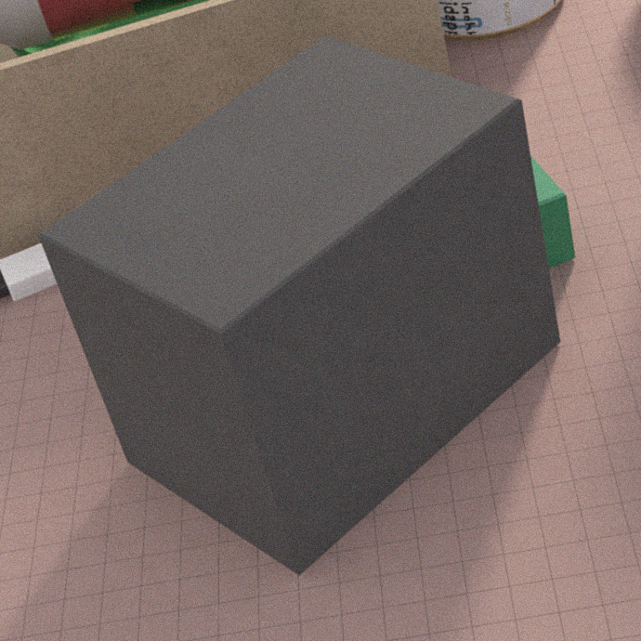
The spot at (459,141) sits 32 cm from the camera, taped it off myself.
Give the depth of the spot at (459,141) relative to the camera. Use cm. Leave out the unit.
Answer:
32
